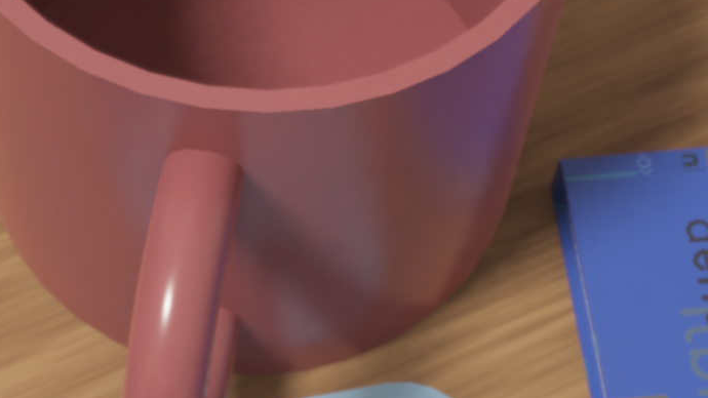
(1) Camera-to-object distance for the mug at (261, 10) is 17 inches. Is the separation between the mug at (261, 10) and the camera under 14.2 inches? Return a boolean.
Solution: False
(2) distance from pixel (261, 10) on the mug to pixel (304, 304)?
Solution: 3.5 inches
